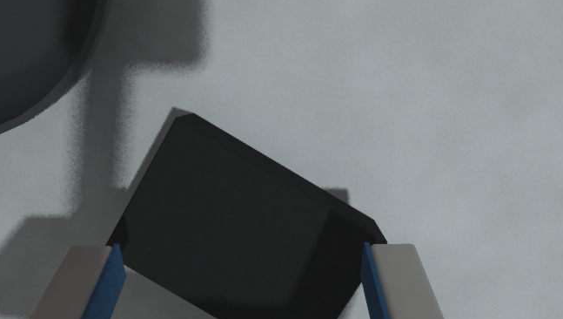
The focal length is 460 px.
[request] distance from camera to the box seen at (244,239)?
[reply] about 171 millimetres
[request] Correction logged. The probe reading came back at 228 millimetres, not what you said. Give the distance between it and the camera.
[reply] 228 millimetres
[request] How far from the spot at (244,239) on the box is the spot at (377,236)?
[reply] about 65 millimetres
